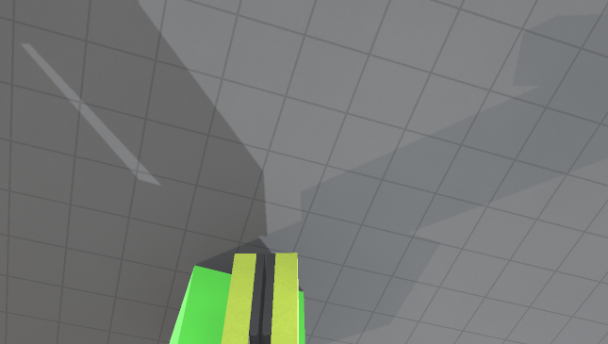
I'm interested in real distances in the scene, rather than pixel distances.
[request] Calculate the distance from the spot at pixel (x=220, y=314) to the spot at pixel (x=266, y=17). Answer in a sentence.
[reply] The straight-line distance between the spot at pixel (x=220, y=314) and the spot at pixel (x=266, y=17) is 3 in.
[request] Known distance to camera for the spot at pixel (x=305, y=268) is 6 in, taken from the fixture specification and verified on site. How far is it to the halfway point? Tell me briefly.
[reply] It works out to 3 in.
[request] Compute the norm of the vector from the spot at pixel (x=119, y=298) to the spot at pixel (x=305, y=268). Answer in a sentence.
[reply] The straight-line distance between the spot at pixel (x=119, y=298) and the spot at pixel (x=305, y=268) is 2 in.
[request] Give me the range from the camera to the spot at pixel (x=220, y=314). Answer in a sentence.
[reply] The camera is separated from the spot at pixel (x=220, y=314) by 5 in.
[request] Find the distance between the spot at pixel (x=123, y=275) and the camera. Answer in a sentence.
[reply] In camera coordinates, the spot at pixel (x=123, y=275) has a depth of 6 in.
